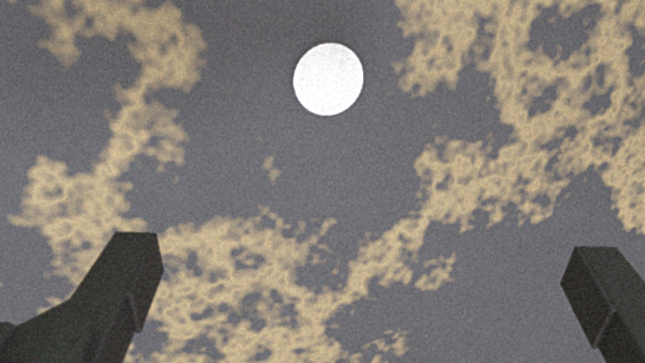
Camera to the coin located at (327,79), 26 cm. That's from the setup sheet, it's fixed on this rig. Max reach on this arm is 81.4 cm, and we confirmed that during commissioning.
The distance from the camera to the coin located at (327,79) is 26 cm.
